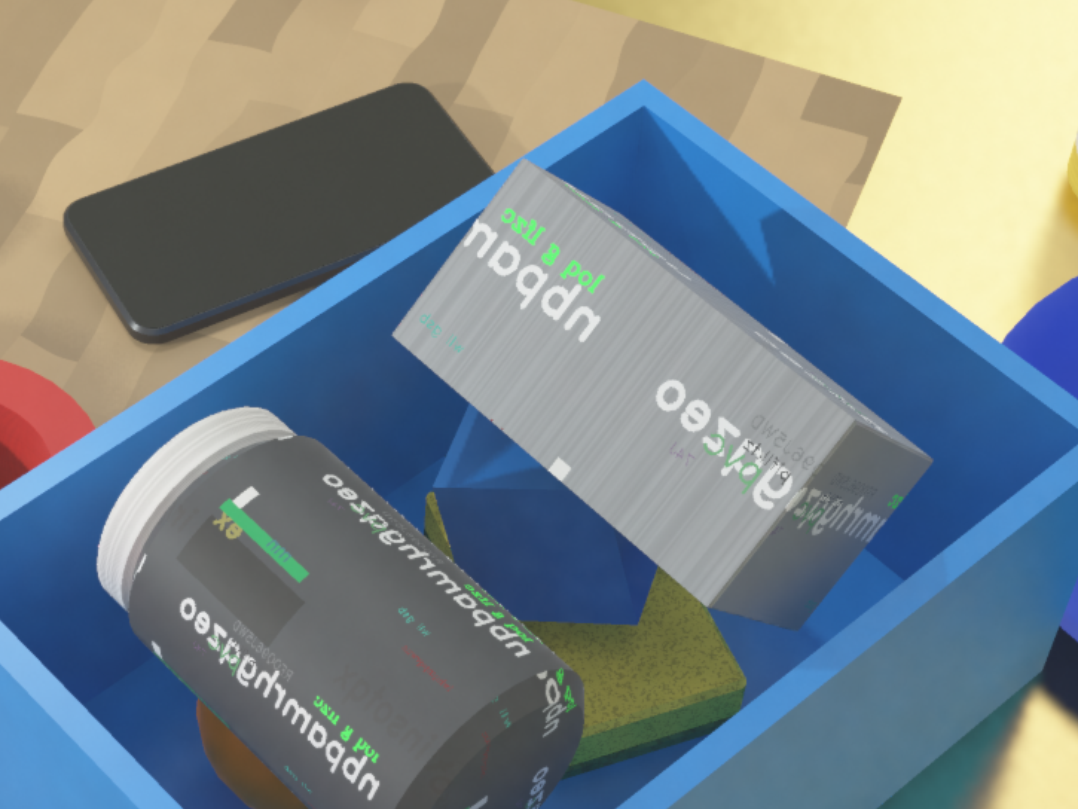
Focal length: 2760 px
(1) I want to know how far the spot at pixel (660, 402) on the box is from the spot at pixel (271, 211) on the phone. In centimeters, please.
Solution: Roughly 28 cm in a straight line.
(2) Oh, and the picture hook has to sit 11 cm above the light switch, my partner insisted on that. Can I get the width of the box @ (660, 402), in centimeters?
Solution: Close to 7 cm.
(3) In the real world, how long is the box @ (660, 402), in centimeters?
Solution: It comes to about 15 cm.
